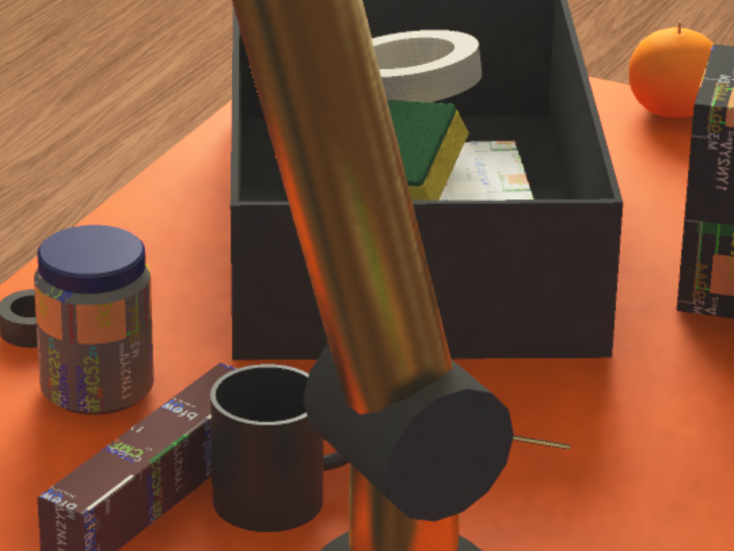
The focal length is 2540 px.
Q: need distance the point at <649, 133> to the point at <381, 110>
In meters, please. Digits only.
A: 0.8
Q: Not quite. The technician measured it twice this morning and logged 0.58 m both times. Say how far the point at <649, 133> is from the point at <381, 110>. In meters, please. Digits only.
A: 0.58
